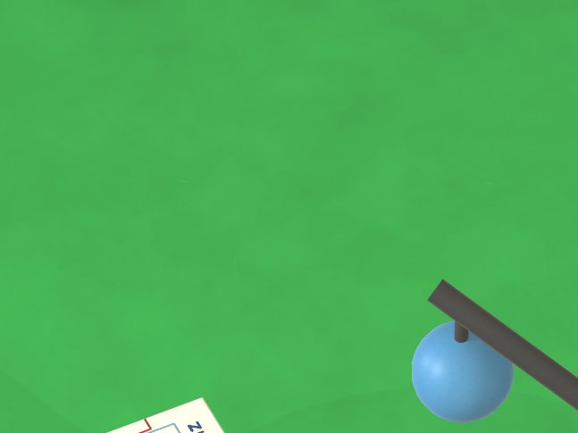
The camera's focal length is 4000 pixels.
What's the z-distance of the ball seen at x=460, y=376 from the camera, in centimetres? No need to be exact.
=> 102 centimeters
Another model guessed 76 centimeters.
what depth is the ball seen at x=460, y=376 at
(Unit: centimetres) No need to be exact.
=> 102 centimeters
